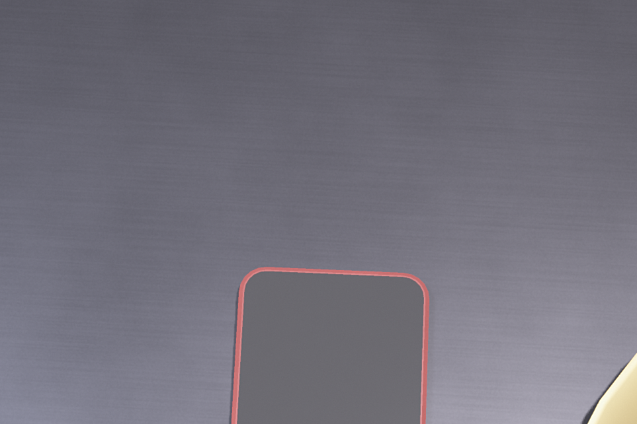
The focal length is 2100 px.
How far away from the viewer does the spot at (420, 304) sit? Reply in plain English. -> Roughly 75.9 centimetres.
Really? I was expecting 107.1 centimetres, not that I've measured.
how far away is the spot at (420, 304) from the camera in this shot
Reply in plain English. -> Somewhere near 75.9 centimetres.
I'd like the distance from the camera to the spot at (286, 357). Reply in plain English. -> 75.2 centimetres or so.
